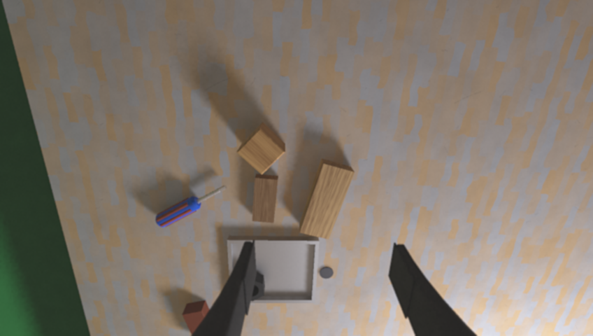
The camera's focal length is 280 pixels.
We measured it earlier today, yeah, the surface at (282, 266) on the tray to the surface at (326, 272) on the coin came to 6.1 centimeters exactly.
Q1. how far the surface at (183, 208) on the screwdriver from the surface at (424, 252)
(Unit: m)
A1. 0.315 meters

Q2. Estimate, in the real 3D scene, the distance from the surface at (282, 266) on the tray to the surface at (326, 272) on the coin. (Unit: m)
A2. 0.061 meters

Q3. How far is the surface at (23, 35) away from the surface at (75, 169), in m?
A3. 0.141 meters

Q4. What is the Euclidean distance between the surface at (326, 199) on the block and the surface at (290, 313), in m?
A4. 0.197 meters

